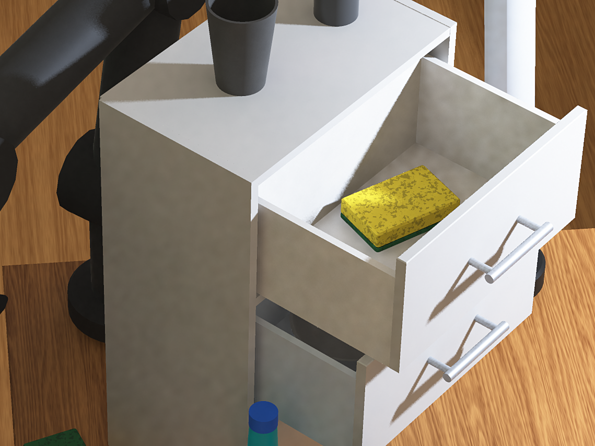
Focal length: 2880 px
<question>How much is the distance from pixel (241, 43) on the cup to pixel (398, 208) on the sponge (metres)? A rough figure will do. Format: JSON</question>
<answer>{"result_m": 0.3}</answer>
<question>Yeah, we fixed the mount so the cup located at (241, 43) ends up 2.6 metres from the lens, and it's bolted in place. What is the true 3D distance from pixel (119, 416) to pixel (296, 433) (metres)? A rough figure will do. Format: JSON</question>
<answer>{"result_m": 0.2}</answer>
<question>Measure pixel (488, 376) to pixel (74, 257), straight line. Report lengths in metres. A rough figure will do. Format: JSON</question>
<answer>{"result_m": 1.5}</answer>
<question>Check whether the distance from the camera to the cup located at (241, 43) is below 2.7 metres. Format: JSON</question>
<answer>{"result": true}</answer>
